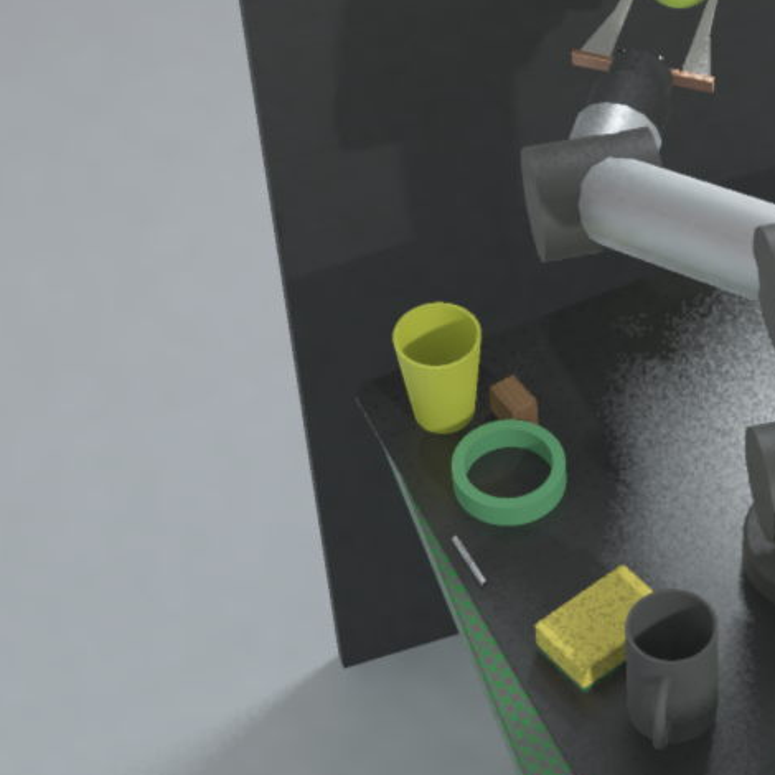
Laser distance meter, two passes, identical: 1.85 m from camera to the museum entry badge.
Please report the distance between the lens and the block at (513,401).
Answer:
2.7 m
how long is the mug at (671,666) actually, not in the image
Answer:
0.13 m
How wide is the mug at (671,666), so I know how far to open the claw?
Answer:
0.07 m
